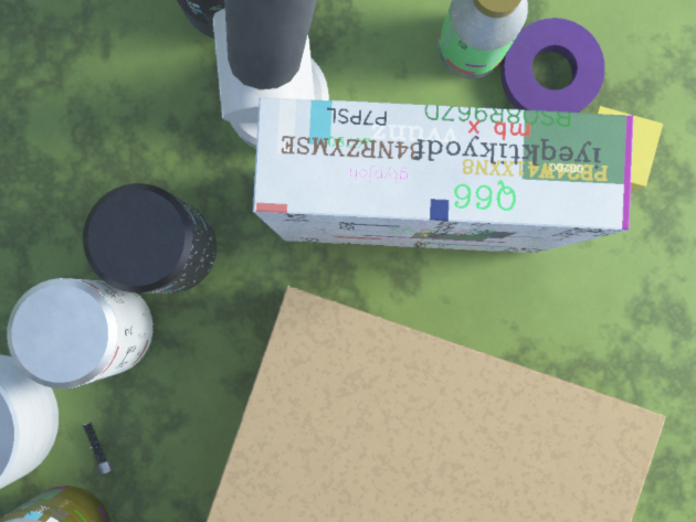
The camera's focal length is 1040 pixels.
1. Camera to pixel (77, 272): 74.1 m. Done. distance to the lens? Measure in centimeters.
74.1 m can't be right. It looks like about 74.1 cm.
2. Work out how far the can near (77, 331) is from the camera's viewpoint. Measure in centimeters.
61.8 cm.
